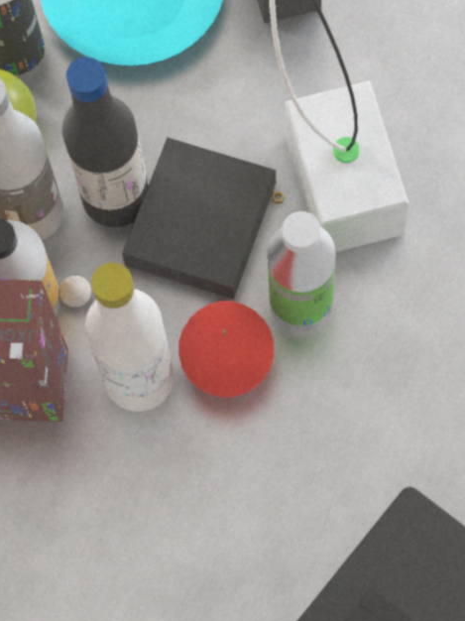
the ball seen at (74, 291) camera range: 1.5 meters
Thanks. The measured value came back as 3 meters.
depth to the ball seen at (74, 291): 3 meters
